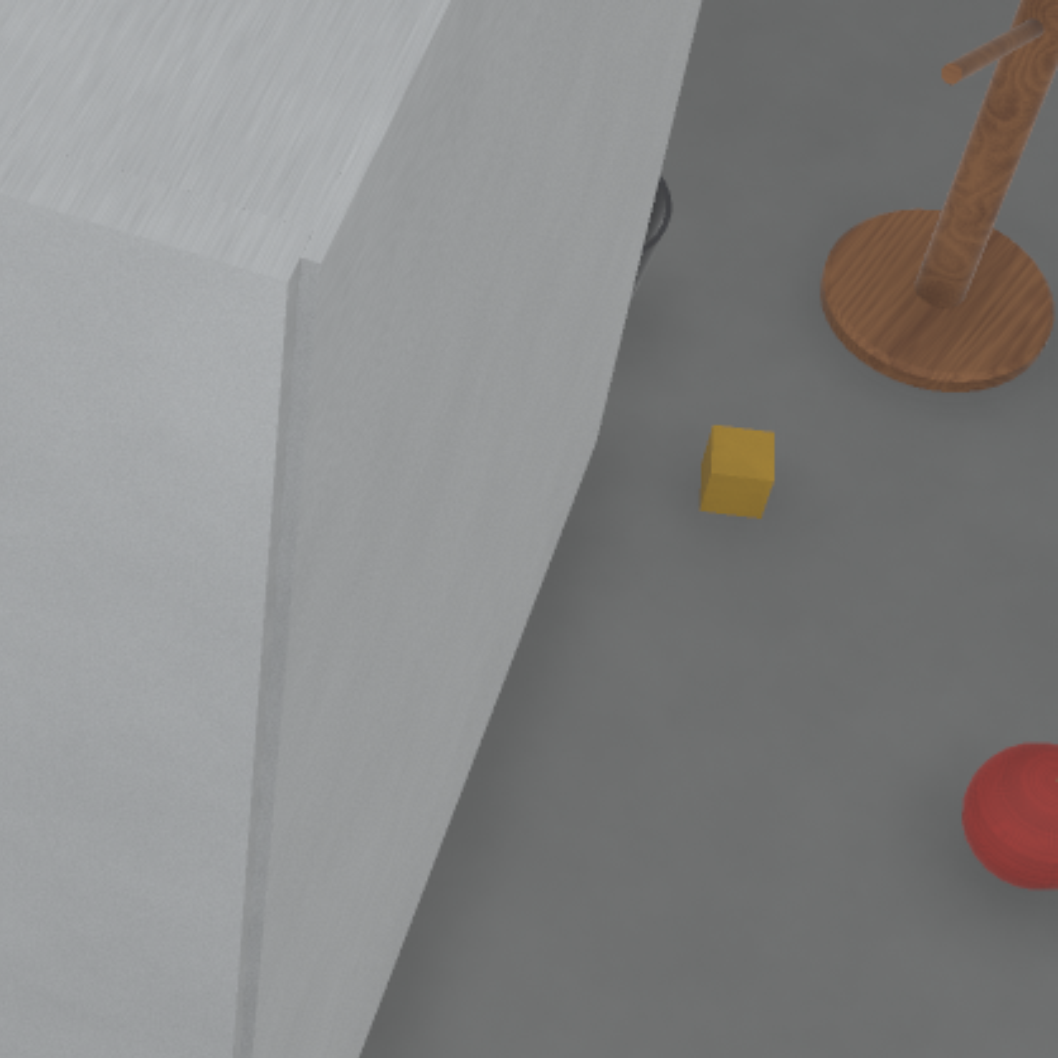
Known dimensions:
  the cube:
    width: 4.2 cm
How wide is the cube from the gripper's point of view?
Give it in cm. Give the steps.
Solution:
Real size = 4.2 cm (as stated)
Answer: 4.2 cm
